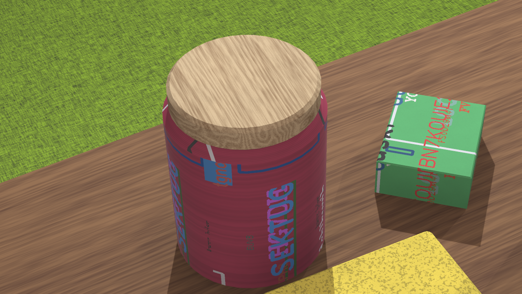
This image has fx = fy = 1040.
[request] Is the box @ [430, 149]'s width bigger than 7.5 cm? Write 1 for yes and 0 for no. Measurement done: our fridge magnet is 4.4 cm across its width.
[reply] 0
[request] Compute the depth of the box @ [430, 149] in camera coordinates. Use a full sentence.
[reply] The range from the camera to the box @ [430, 149] is 64.4 cm.
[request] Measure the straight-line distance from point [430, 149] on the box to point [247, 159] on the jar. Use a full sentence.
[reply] Taking depth into account, point [430, 149] on the box and point [247, 159] on the jar are 16.2 cm apart.
